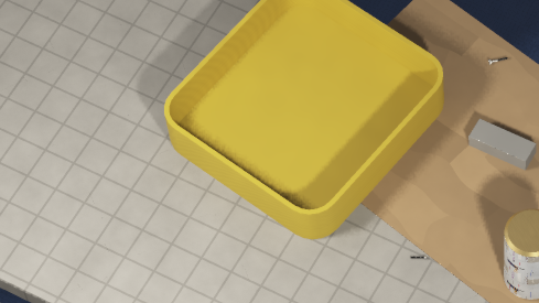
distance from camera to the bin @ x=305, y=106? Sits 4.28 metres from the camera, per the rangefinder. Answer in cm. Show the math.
Depth = 428.0 cm (given)
Answer: 428.0 cm
